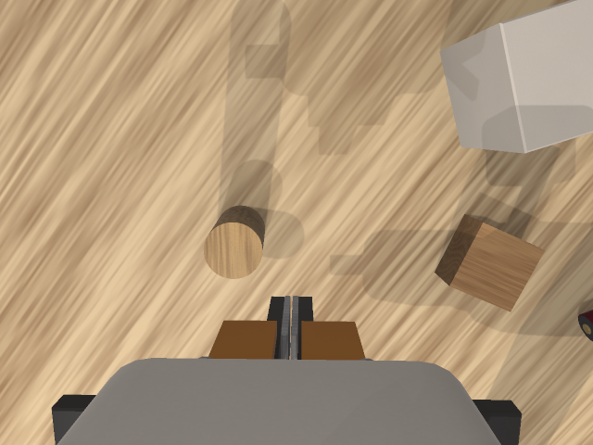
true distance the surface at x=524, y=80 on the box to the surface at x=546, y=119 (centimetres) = 1.9
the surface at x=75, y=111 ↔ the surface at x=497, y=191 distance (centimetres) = 24.2
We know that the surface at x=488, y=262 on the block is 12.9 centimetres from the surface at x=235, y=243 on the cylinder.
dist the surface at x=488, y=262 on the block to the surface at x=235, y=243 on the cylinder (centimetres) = 12.9
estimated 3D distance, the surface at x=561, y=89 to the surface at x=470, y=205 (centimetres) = 8.5
